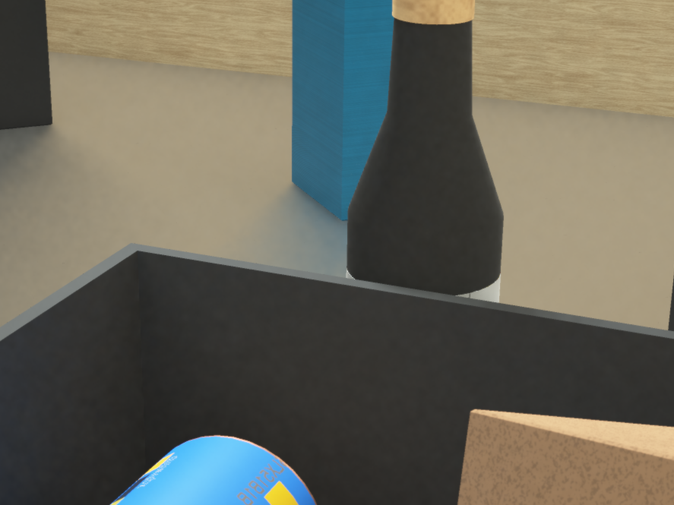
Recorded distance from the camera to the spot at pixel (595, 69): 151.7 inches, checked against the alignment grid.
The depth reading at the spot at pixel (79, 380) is 21.7 inches.
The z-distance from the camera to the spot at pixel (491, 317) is 20.9 inches.
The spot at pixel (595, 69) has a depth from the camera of 151.7 inches.
